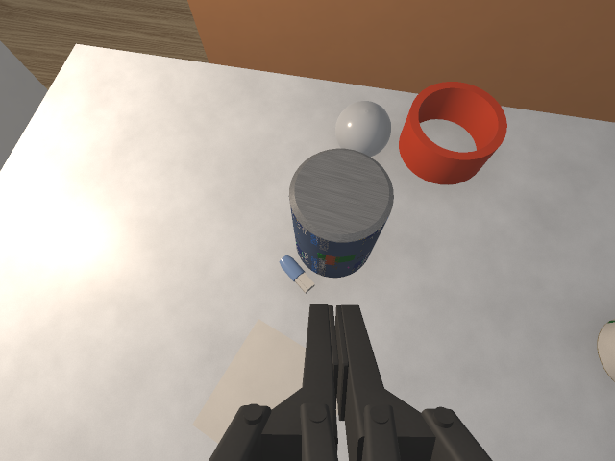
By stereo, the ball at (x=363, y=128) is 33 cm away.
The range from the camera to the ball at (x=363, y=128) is 33 cm.
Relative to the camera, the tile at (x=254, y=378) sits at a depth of 29.9 cm.
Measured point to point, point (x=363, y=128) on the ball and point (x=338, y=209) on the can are 12.8 cm apart.
